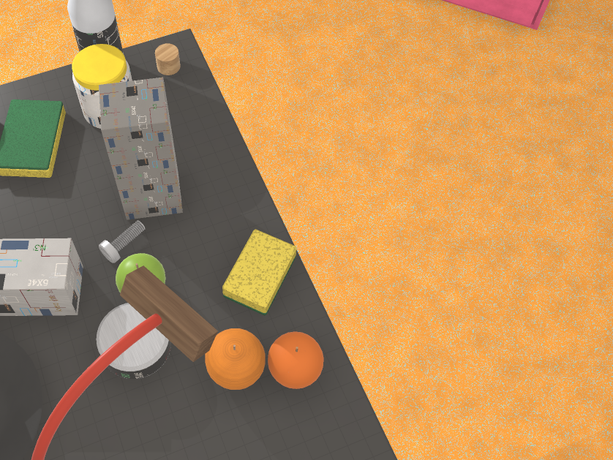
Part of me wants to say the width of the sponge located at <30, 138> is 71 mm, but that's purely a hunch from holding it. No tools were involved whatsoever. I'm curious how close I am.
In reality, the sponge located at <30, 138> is 80 mm wide.
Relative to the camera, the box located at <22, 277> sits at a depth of 916 mm.
